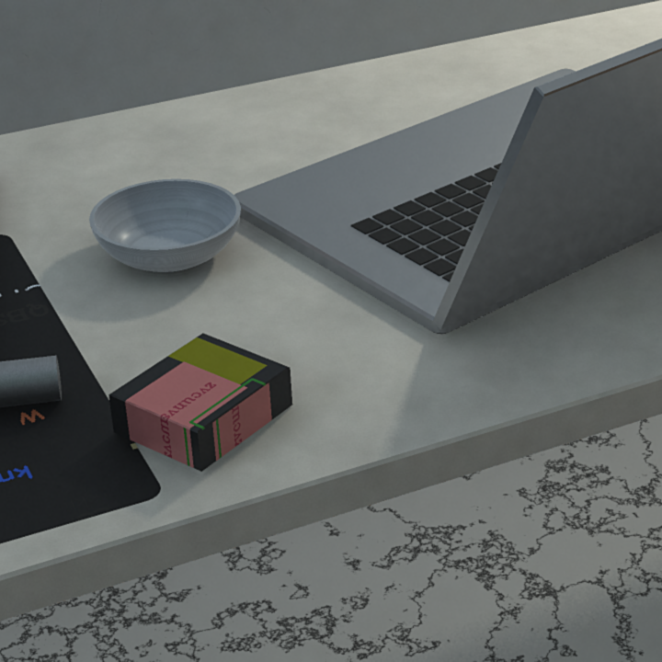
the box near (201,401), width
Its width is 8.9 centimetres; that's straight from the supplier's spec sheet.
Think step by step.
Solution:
Physical size ≈ 8.9 cm (from the question)
No estimate is needed, so the answer is 8.9 cm.
